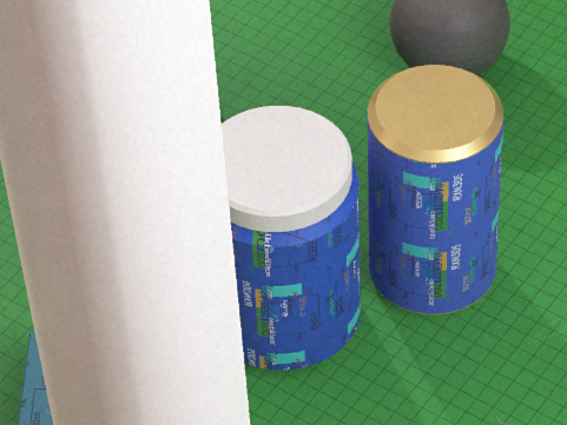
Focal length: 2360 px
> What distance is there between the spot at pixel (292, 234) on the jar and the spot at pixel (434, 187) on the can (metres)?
0.074 metres
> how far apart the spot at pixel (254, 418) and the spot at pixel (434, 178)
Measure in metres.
0.152 metres
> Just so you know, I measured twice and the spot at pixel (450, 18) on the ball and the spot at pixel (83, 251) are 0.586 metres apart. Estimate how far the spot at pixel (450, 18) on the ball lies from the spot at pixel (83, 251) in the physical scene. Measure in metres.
0.586 metres
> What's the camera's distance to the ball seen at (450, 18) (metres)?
1.271 metres
